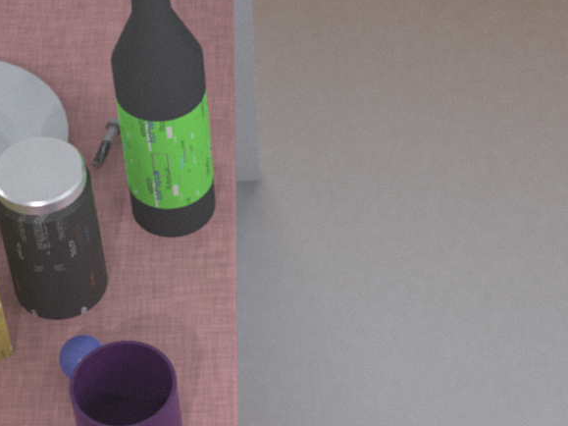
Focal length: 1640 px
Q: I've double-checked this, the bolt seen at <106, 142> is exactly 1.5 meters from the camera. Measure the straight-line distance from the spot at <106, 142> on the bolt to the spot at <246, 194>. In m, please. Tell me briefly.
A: 1 meter
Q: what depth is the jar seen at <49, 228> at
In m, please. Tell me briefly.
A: 1.3 meters.
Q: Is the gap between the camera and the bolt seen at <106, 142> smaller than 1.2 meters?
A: No.
